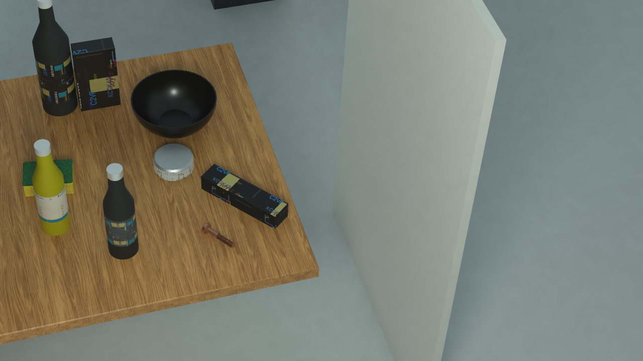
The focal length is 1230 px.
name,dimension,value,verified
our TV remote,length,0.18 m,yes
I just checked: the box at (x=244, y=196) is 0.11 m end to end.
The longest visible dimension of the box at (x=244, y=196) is 0.11 m.
